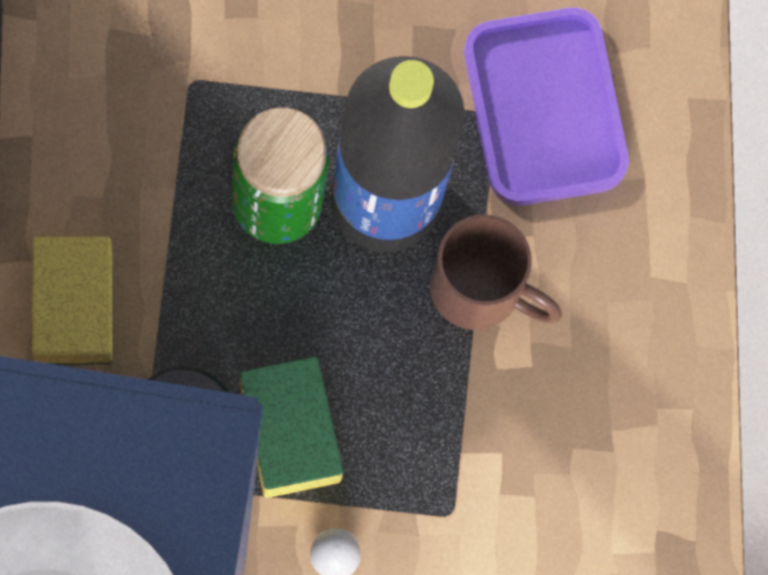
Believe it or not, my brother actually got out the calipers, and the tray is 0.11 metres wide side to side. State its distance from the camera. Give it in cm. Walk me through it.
True size = 11.0 cm (given)
Edge pixels: (477, 120), (614, 92)
Size in pixels = sqrt((614 - 477)^2 + (120 - 92)^2) = 140 px
Focal length: about 3120 px
Distance from the camera = focal length * true size / size in pixels = 3120 * 11.0 / 140 = 245.1 cm
